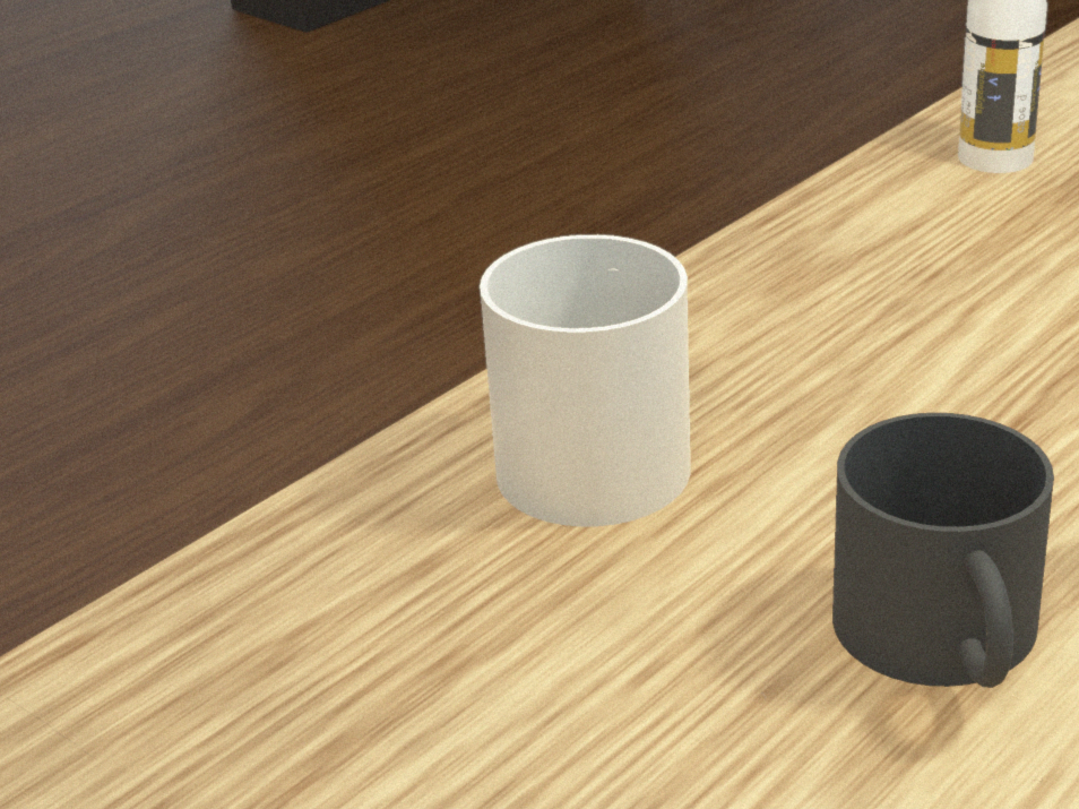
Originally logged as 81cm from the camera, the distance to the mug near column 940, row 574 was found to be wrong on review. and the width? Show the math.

Depth: about 76.0 cm
Endpoints: (835, 544), (1045, 555)
Size in pixels = sqrt((1045 - 835)^2 + (555 - 544)^2) = 210 px
Focal length: about 1910 px
Physical size = depth * size in pixels / focal length = 76.0 * 210 / 1910 = 8.4 cm
